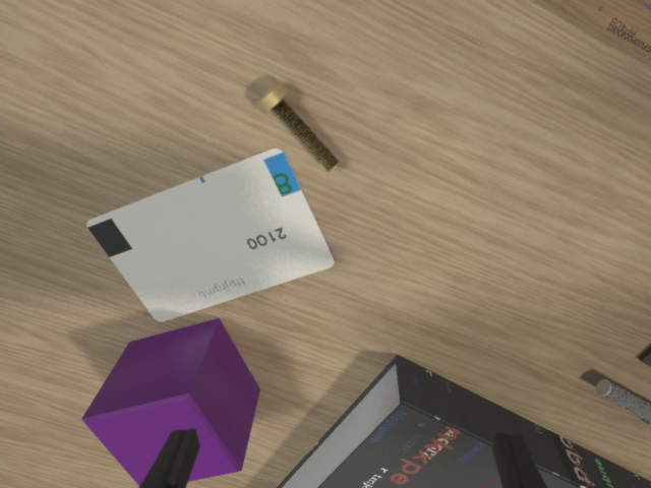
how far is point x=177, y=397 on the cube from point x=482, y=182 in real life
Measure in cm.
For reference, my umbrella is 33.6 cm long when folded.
13.6 cm.
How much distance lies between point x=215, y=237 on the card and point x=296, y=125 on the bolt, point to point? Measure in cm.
5.9 cm.
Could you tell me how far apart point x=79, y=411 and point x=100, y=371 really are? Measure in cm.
3.3 cm.
